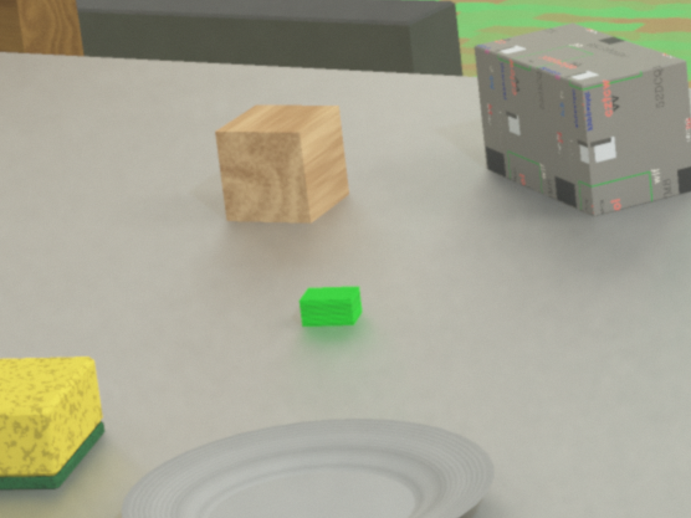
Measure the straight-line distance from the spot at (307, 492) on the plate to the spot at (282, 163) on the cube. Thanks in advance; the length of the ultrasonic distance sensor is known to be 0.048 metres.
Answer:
0.41 metres
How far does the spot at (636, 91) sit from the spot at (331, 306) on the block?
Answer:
Roughly 0.23 metres.
